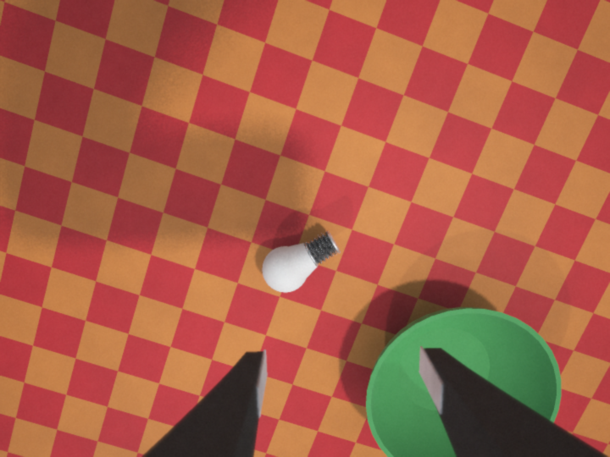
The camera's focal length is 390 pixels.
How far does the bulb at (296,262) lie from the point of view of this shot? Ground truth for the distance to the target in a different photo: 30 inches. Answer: 9.2 inches.
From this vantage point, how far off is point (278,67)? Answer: 9.3 inches.
